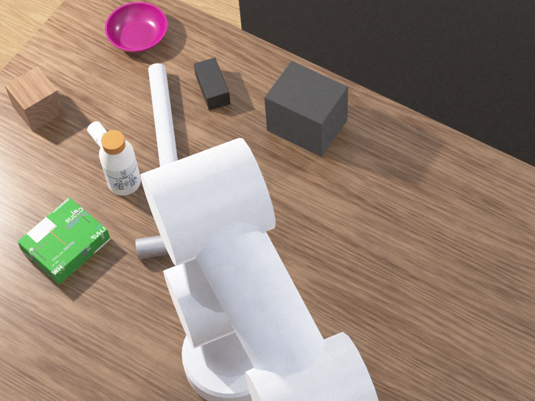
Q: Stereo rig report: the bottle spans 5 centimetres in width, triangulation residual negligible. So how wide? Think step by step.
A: True span ≈ 5.0 cm (given)
There's nothing to calculate: the width is 5.0 cm.
